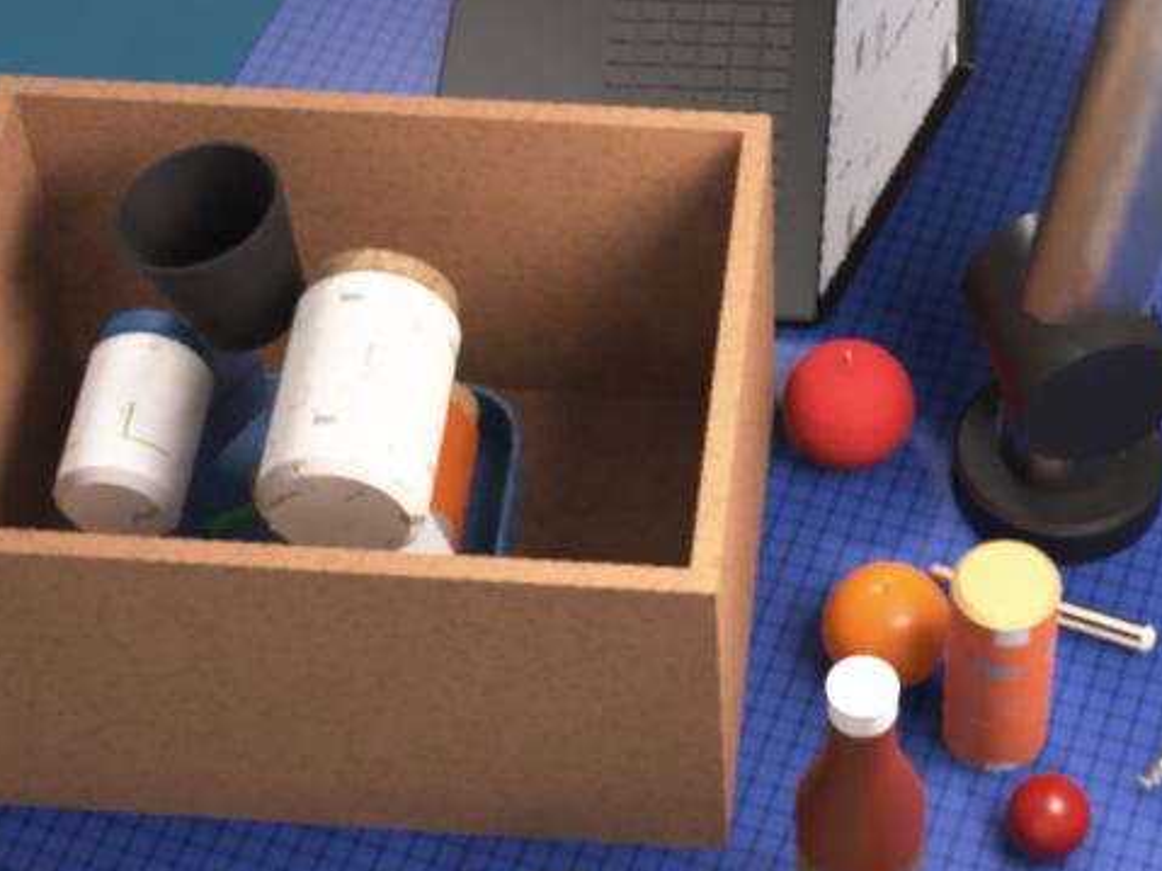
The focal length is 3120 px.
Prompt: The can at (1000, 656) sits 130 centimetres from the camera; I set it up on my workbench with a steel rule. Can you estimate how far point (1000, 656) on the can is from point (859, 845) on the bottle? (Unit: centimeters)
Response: around 13 centimetres

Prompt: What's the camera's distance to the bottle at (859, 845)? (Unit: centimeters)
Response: around 121 centimetres

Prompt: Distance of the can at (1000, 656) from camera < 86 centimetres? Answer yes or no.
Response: no

